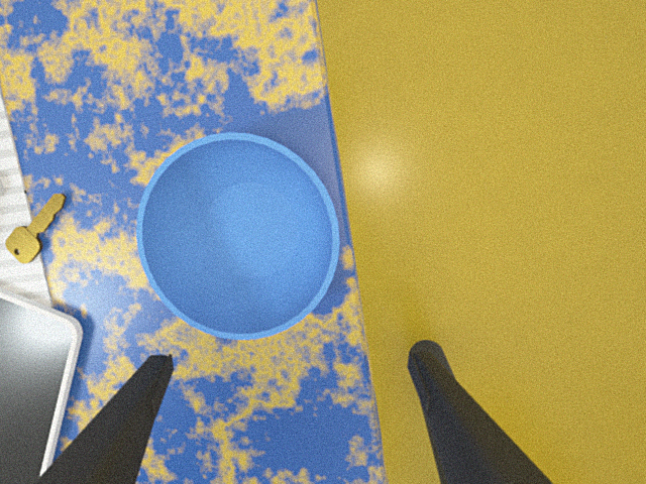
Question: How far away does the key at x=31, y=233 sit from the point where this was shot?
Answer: 23.3 centimetres

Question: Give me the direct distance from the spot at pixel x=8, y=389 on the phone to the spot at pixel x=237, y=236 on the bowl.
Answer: 17.7 centimetres

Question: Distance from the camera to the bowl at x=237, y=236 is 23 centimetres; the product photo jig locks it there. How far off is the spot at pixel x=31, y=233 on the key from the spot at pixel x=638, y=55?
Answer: 124.4 centimetres

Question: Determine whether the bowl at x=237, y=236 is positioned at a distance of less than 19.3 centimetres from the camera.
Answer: no

